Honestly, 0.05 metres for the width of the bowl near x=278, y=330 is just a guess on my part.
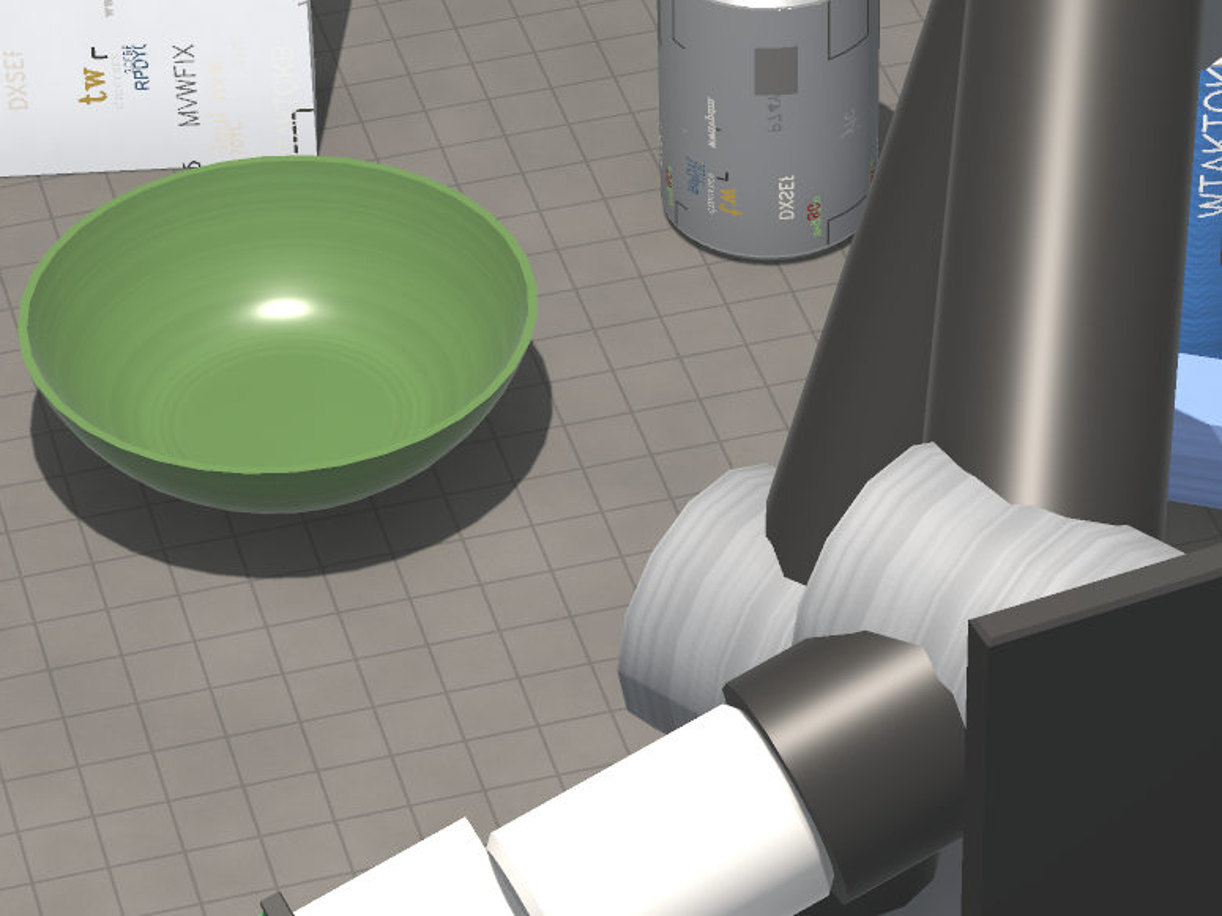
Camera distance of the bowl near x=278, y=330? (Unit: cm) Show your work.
Physical span ≈ 16.4 cm
Endpoints: (18, 334), (532, 334)
Span in pixels = 532 − 18 = 514 px
Focal length ≈ 5470 px
Distance = focal length × physical span / span in pixels = 5470 × 16.4 / 514 = 174.5 cm
